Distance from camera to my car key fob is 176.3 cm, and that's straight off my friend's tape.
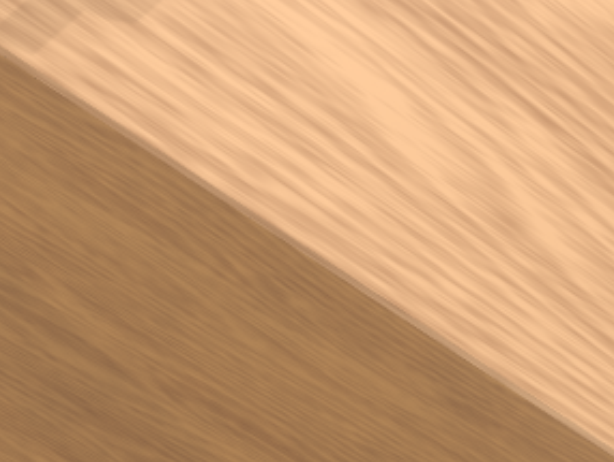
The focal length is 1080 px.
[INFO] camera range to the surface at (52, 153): 105.3 cm
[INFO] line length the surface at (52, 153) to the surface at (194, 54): 85.7 cm
